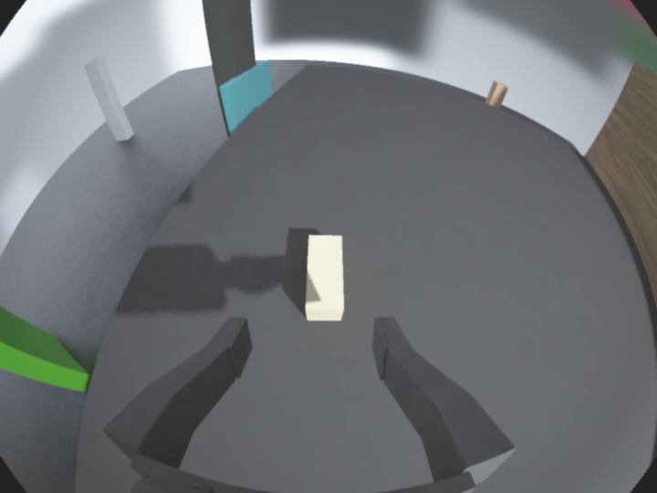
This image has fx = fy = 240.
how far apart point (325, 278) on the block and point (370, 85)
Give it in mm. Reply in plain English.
Close to 539 mm.

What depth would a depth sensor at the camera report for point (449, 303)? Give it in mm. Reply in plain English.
It's roughly 207 mm from the lens.

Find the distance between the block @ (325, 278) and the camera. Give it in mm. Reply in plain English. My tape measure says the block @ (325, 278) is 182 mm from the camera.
I'll go with the given 182 mm.

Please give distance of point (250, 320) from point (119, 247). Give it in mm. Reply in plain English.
1675 mm

